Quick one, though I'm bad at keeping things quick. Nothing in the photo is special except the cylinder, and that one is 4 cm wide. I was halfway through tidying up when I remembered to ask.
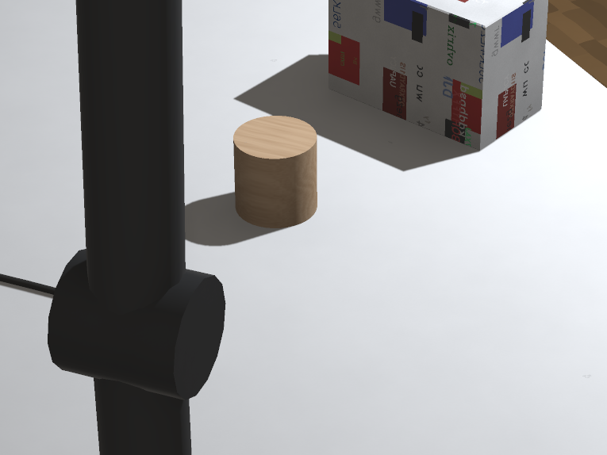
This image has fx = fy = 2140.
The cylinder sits 102.5 cm from the camera.
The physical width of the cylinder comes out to 4 cm.
